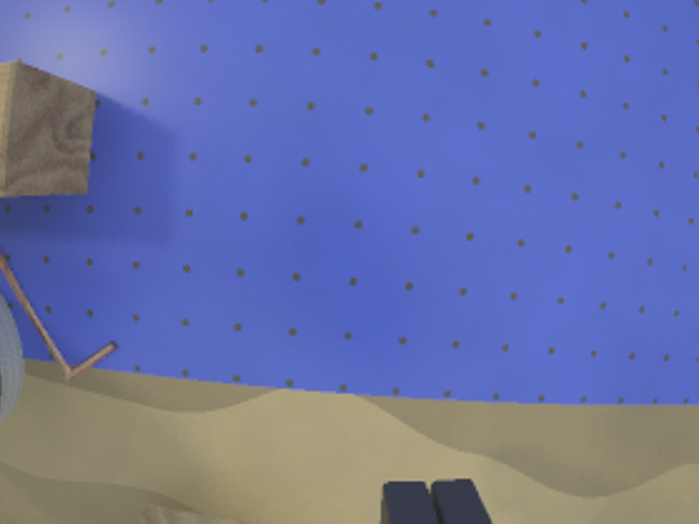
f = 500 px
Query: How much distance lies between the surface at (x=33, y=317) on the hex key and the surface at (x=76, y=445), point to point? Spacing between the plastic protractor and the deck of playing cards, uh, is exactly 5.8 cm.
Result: Around 5 cm.
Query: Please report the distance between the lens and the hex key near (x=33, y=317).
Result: The depth is 14.3 cm.
